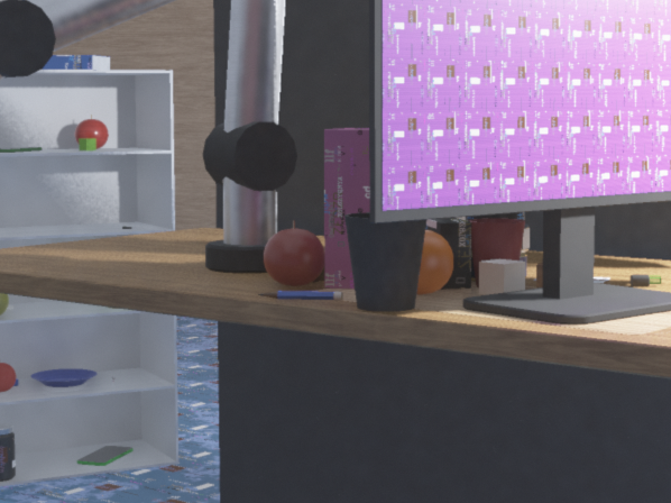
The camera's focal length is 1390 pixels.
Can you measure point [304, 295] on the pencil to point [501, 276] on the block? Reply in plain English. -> About 0.23 m.
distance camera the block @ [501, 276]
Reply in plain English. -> Around 1.58 m.
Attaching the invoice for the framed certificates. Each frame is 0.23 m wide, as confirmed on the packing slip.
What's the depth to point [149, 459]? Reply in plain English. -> It's roughly 3.34 m from the lens.
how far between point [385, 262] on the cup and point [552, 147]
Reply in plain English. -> Approximately 0.21 m.
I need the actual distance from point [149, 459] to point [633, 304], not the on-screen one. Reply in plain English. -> The distance is about 2.09 m.
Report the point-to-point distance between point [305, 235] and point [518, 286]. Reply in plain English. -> I get 0.26 m.
